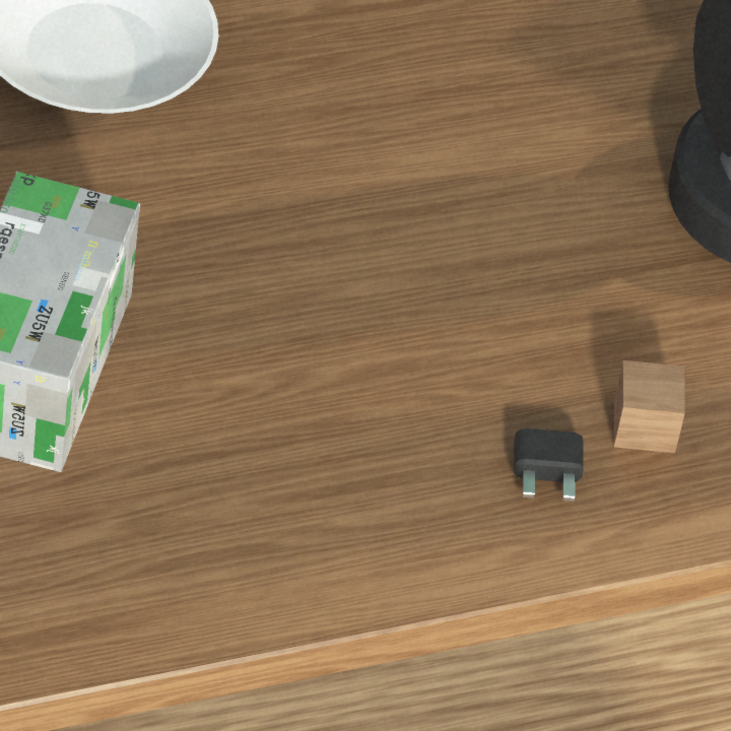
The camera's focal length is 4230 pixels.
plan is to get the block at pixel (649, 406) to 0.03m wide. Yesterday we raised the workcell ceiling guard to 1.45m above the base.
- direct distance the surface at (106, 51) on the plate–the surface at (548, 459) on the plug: 0.39m.
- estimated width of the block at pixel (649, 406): 0.04m.
